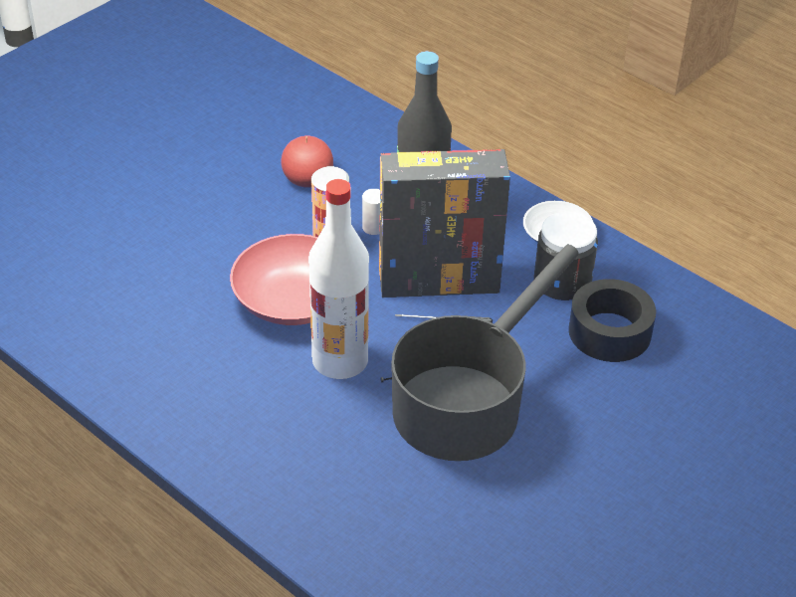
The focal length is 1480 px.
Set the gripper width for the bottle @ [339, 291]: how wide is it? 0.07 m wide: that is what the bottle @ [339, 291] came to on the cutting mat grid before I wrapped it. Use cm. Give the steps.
True span ≈ 7.0 cm (as stated)
Answer: 7.0 cm
